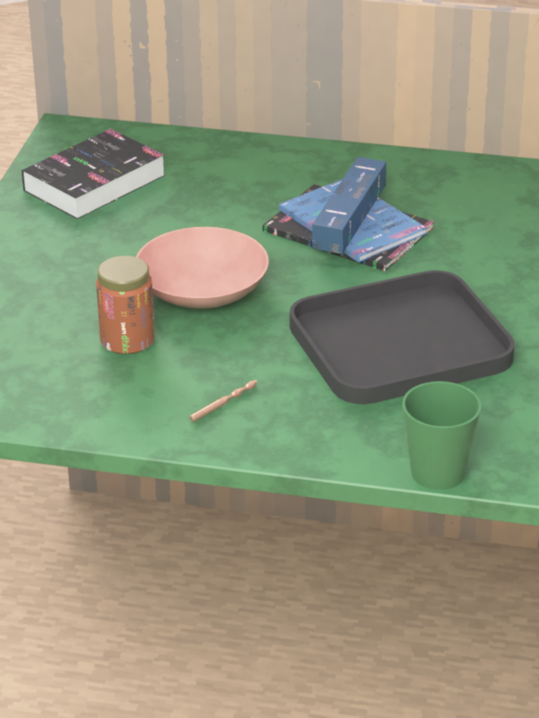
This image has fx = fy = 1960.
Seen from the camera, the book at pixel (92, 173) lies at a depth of 2.9 m.
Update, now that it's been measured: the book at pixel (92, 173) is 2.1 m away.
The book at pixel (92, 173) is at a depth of 2.1 m.
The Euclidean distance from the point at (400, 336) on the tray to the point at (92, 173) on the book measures 0.4 m.
